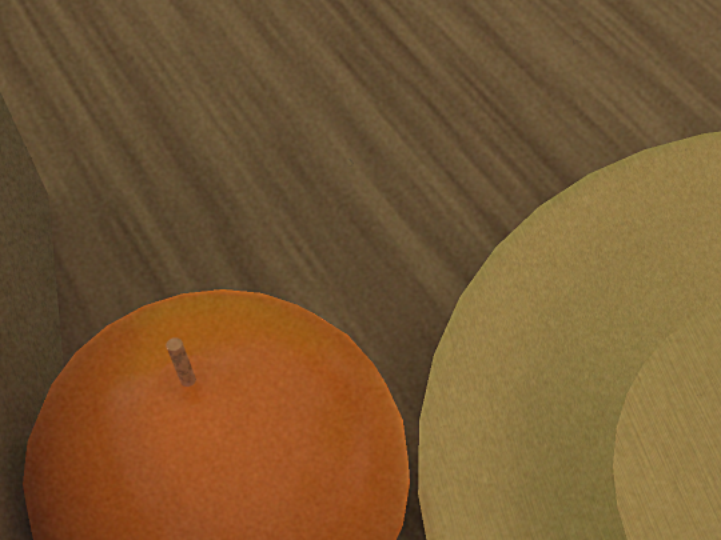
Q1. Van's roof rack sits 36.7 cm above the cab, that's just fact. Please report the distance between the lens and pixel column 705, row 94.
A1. 30 cm

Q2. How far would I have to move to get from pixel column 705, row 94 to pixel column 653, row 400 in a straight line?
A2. 11.4 cm

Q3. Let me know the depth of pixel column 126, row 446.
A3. 16.4 cm

